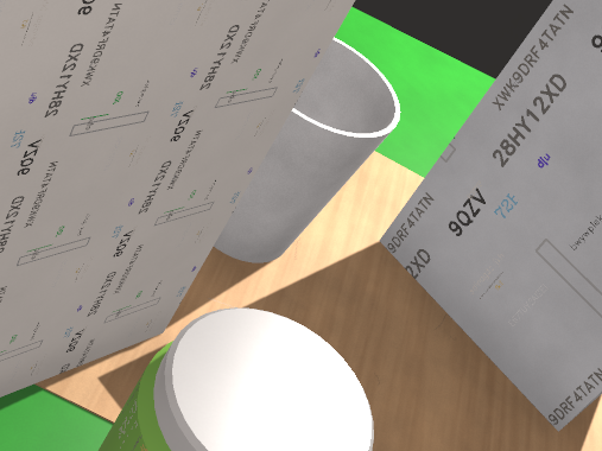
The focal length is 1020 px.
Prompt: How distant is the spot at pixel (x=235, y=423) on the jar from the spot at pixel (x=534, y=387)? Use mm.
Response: Looks like 299 mm.

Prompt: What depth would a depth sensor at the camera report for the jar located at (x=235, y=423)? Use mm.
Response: 349 mm from the camera.

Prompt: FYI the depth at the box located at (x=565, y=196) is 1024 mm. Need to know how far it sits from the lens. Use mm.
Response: The depth is 1024 mm.

